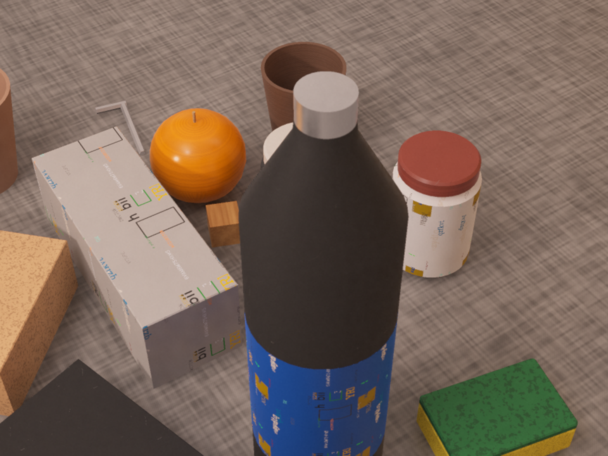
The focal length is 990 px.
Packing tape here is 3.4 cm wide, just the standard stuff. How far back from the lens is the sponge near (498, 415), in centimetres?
The range from the camera to the sponge near (498, 415) is 66.3 centimetres.
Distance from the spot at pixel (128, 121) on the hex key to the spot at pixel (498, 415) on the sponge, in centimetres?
As the crow flies, the spot at pixel (498, 415) on the sponge to the spot at pixel (128, 121) on the hex key is 44.5 centimetres.
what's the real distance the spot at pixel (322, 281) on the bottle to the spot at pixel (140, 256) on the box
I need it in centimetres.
Taking depth into account, the spot at pixel (322, 281) on the bottle and the spot at pixel (140, 256) on the box are 25.6 centimetres apart.
